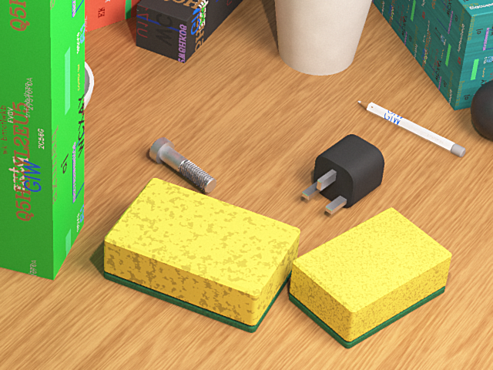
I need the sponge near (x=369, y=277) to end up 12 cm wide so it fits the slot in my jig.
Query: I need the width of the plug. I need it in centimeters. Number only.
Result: 5.3
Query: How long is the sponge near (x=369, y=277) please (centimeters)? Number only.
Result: 10.1
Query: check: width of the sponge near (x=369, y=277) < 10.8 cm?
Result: yes
